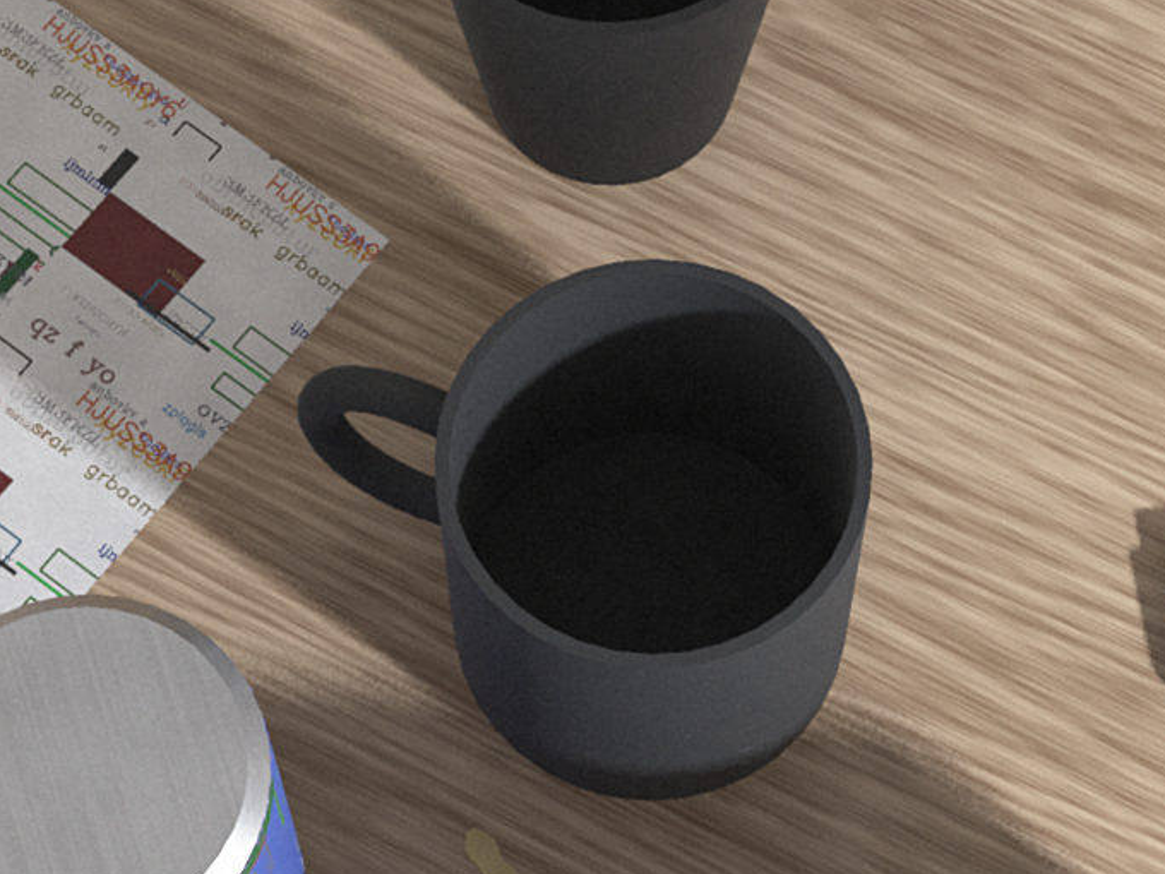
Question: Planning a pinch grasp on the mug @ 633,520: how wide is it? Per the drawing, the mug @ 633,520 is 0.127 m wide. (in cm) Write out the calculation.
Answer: True span = 12.7 cm (from the question)
There's nothing to calculate: the width is 12.7 cm.
